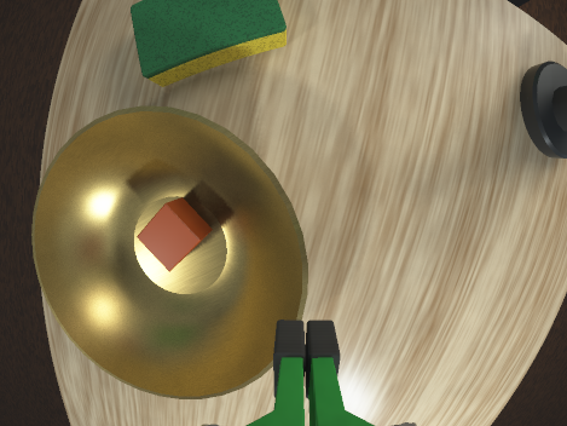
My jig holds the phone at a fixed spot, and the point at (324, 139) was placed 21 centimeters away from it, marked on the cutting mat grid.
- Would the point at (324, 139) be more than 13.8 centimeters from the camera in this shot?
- yes
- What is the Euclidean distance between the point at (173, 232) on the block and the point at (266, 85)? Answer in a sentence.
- I get 12.3 centimeters.
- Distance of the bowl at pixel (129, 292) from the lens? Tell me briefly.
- 22 centimeters.
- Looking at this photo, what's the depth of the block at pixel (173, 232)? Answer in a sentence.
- The camera is 18.5 centimeters from the block at pixel (173, 232).
